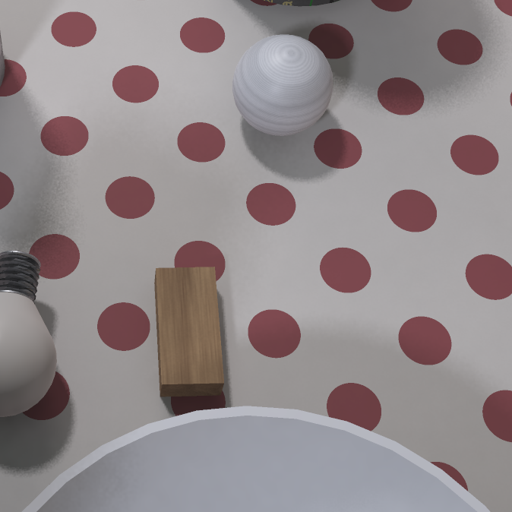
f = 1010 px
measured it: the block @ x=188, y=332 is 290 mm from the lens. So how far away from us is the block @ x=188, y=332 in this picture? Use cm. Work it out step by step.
Distance ≈ 29.0 cm (from the question)
So the depth is 29.0 cm.
